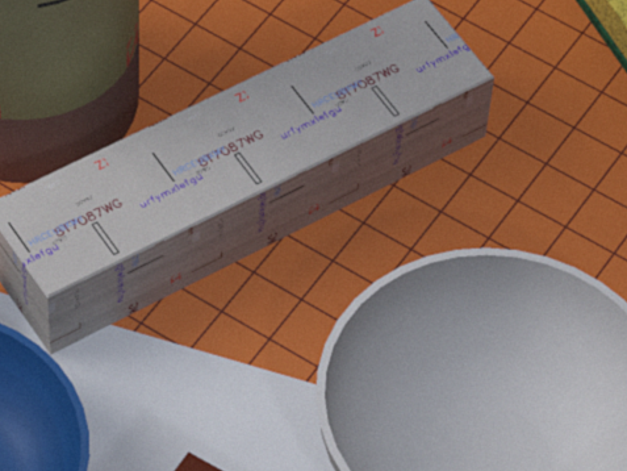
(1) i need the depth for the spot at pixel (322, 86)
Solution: 112.5cm
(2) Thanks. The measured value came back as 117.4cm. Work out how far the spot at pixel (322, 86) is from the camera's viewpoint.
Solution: 117.4cm
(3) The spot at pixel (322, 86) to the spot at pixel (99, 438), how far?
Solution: 16.7cm
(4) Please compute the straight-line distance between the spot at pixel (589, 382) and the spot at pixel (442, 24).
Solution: 16.4cm
